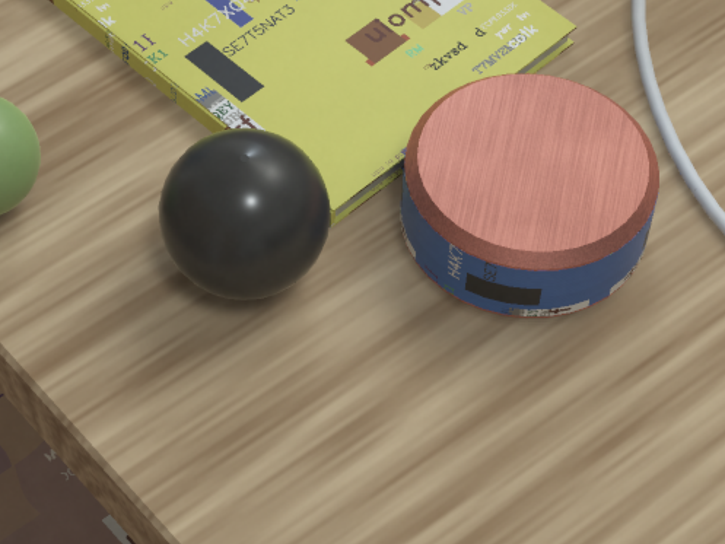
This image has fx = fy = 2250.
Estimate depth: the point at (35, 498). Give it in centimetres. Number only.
155.3

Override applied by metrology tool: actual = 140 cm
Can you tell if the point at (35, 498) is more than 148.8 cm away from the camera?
No.

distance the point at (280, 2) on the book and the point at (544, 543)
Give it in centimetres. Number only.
21.4

